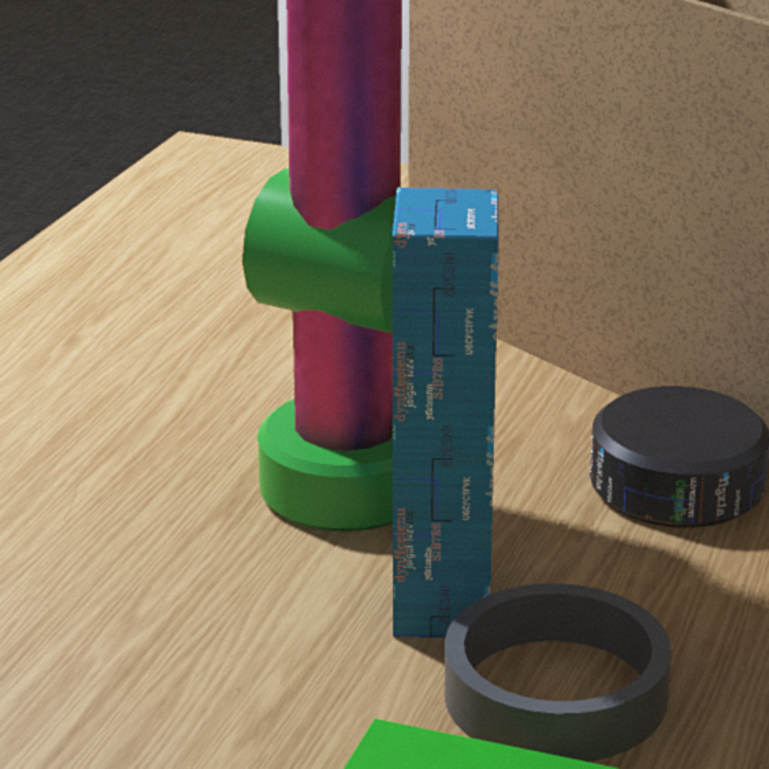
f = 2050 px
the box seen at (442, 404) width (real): 41 millimetres.
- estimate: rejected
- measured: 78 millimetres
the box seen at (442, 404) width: 78 millimetres.
